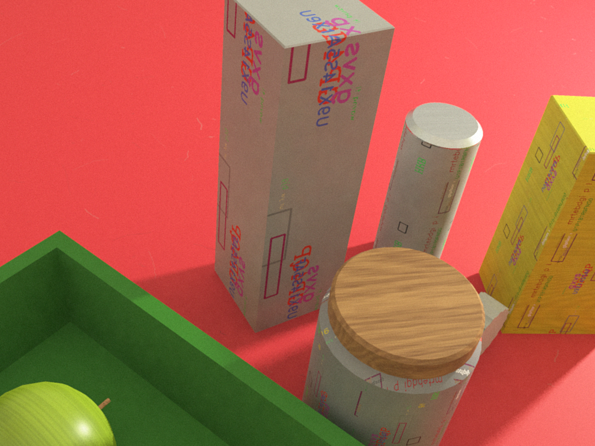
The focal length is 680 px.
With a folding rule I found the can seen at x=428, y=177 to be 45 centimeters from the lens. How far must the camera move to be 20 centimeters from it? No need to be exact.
25 centimeters.
